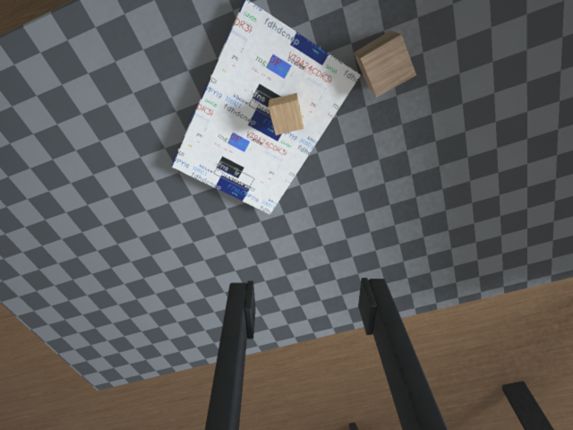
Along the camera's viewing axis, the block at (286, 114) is 32.5 cm out.
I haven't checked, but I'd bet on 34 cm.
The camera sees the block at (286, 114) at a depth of 32.5 cm.
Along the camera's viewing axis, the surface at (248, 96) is 34.4 cm out.
